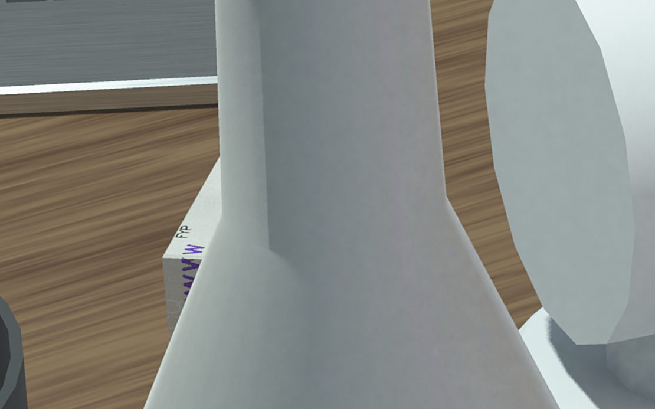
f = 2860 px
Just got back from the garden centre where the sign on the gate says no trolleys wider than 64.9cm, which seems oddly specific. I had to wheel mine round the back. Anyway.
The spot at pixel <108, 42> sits 108.9cm from the camera.
